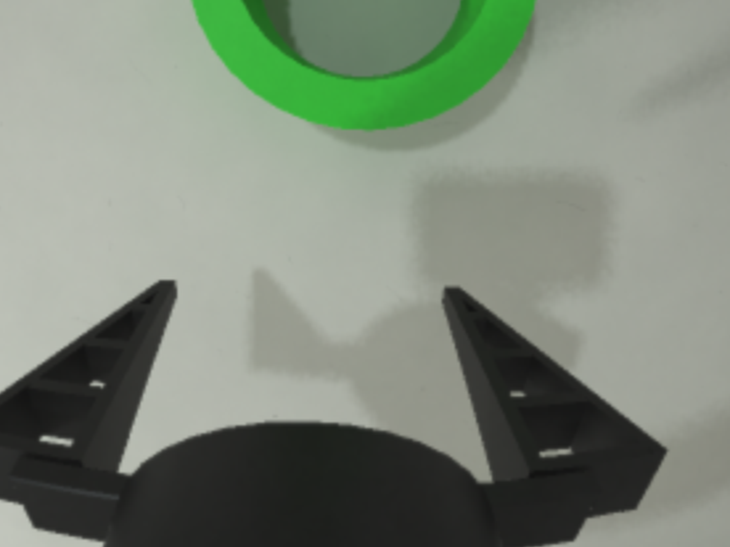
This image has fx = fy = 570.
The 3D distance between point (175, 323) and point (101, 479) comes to 155mm.
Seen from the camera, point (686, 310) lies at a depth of 238mm.
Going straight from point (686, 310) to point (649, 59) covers 116mm.
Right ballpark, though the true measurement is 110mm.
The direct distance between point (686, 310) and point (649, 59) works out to 110mm.
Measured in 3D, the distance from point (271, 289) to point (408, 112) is 97mm.
